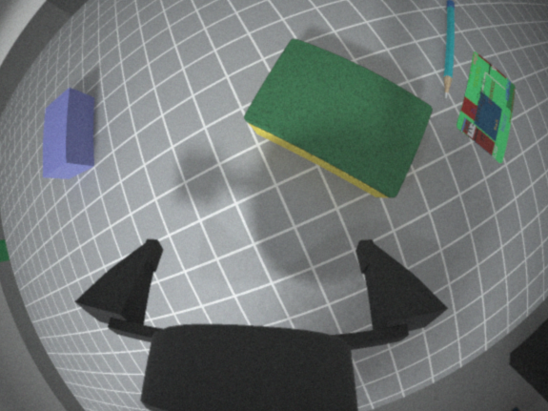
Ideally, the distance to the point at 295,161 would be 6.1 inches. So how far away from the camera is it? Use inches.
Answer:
6 inches
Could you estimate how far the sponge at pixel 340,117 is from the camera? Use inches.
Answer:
4.5 inches
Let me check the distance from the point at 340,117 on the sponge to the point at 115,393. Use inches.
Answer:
15.2 inches
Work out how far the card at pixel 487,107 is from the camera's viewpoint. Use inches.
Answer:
5 inches
